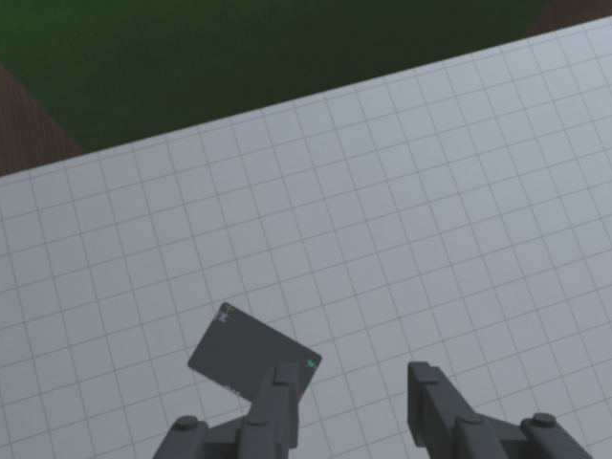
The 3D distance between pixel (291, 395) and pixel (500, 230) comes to 35 centimeters.
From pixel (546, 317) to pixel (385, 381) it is 14 centimeters.
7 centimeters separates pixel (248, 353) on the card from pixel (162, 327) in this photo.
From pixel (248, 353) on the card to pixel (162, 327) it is 7 centimeters.
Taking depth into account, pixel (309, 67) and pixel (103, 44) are 44 centimeters apart.
